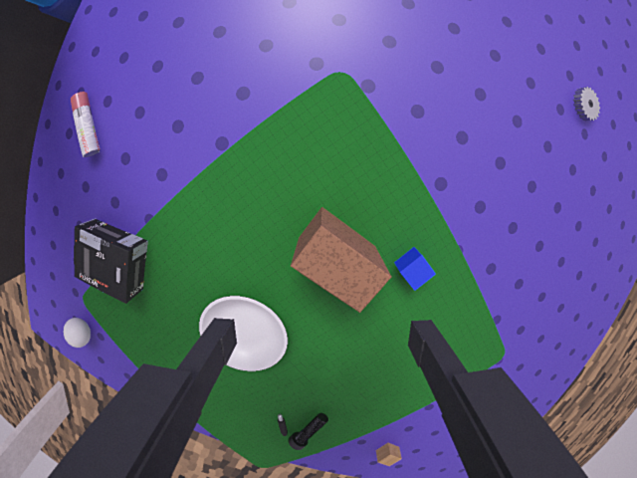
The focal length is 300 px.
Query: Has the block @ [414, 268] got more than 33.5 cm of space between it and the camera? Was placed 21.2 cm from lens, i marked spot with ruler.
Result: no
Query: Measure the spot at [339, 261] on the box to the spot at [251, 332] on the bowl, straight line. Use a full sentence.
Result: Taking depth into account, the spot at [339, 261] on the box and the spot at [251, 332] on the bowl are 12.9 cm apart.
